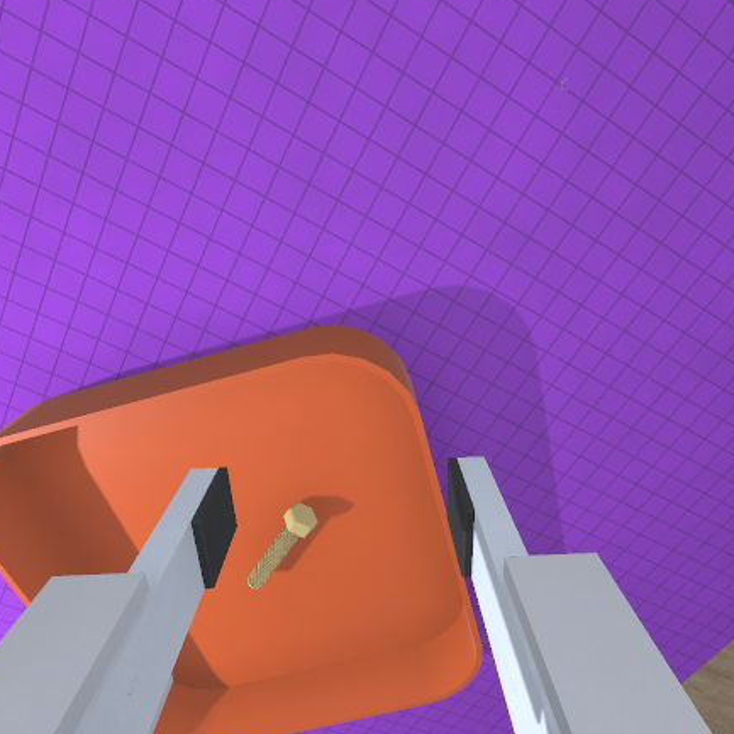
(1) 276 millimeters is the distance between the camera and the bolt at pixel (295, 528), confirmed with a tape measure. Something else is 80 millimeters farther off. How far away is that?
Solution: 356 millimeters
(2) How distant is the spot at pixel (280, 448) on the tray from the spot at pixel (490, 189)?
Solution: 195 millimeters
